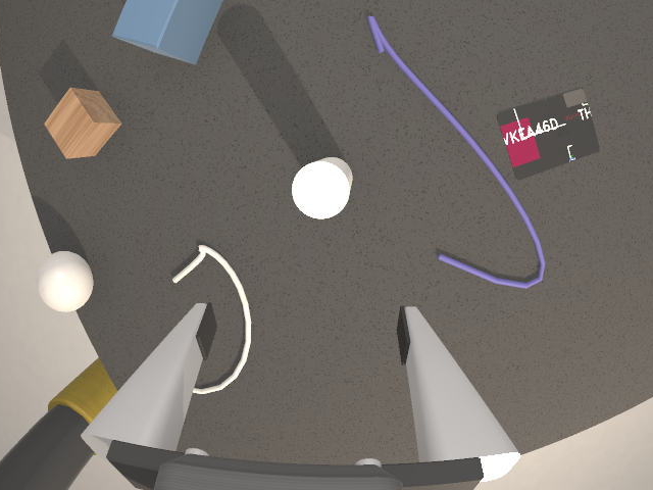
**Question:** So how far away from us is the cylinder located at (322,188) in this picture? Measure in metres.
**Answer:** 0.207 m

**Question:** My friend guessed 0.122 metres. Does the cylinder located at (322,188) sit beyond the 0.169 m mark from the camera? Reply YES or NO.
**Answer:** YES

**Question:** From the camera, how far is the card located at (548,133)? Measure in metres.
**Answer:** 0.264 m

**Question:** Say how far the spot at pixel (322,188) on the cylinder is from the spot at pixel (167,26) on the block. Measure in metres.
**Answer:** 0.149 m

